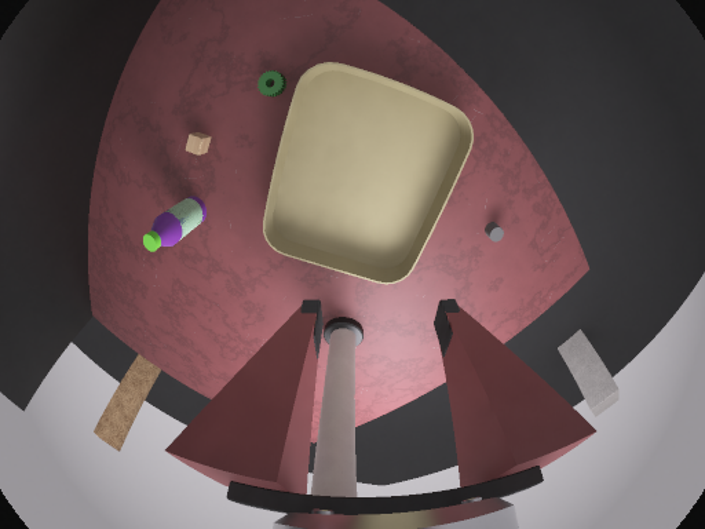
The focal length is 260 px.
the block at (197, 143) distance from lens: 34.3 cm
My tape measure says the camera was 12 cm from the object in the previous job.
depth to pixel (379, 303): 53.6 cm
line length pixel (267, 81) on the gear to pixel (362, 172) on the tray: 21.1 cm
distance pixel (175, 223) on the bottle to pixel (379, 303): 41.6 cm
